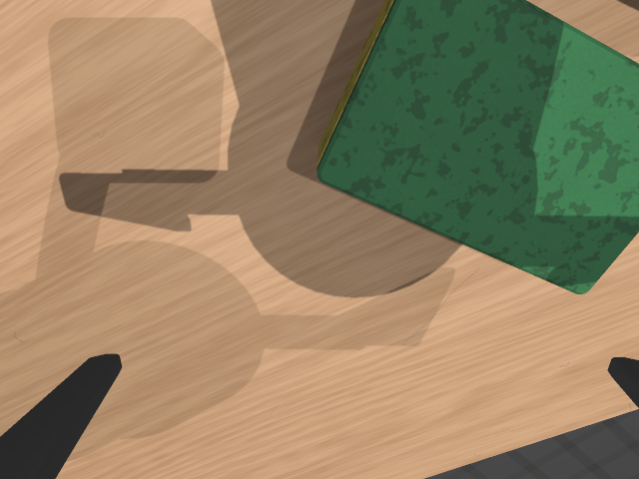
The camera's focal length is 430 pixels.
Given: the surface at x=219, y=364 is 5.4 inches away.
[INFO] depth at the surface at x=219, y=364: 5.4 inches
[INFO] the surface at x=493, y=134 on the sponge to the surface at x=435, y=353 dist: 3 inches
